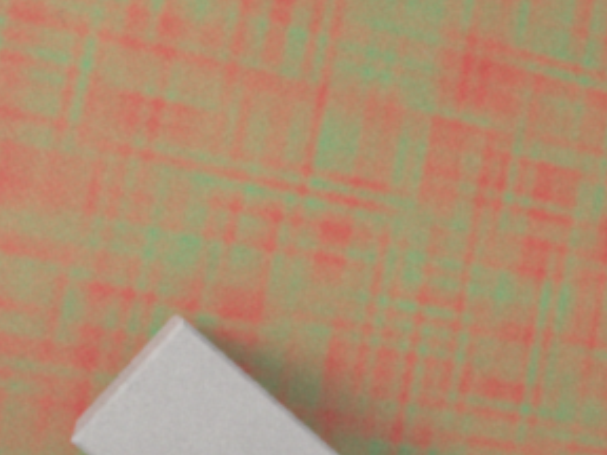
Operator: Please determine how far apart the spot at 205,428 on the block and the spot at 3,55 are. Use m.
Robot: 0.098m.
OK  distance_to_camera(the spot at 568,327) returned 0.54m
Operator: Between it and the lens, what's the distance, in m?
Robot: 0.54m.
